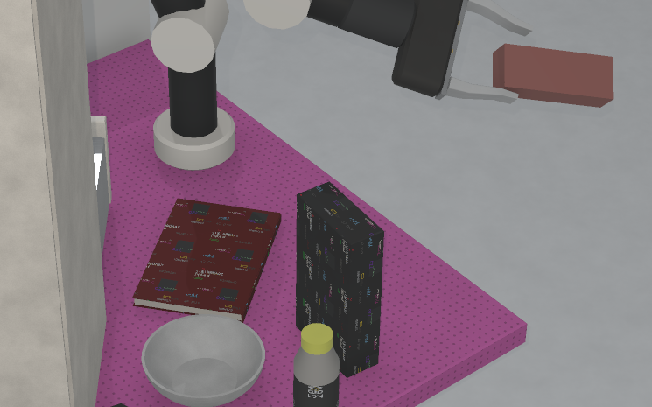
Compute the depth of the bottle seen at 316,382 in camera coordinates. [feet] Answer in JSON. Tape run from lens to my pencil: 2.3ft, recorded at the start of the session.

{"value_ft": 5.7}

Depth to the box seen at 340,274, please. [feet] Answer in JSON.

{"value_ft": 5.9}

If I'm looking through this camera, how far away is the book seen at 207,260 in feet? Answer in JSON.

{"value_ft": 6.5}

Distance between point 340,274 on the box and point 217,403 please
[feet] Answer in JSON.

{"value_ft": 0.6}

